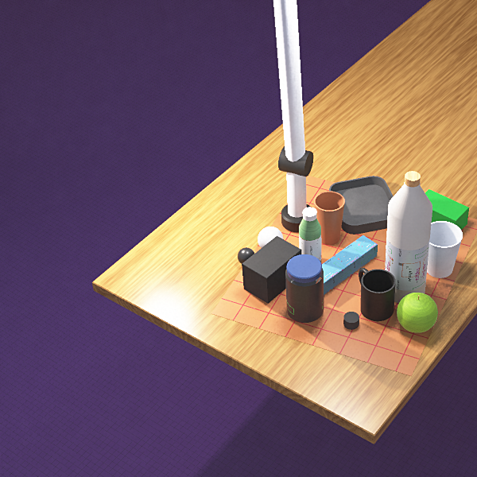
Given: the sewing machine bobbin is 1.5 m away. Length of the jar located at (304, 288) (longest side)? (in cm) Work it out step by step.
Distance from the camera: about 207.8 cm
Opposite edges: (304, 254), (304, 322)
Size in the image = 322 - 254 = 68 px
Focal length: about 1020 px
Actual size = distance from the camera * size in the image / focal length = 207.8 * 68 / 1020 = 13.9 cm
